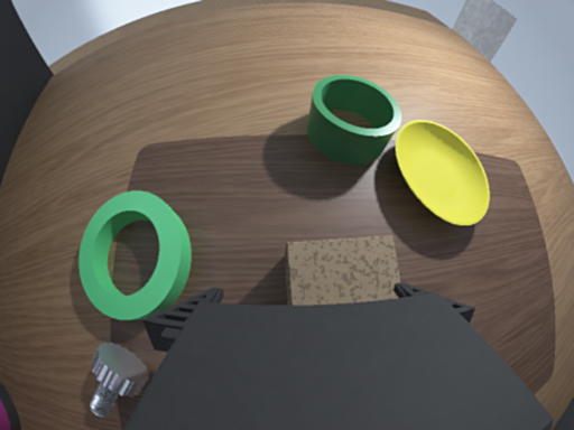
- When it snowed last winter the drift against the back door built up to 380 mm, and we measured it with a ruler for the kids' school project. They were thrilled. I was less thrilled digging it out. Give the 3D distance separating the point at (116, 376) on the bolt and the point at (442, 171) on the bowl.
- about 371 mm
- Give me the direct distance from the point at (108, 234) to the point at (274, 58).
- about 323 mm
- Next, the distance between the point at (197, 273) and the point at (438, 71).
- about 531 mm
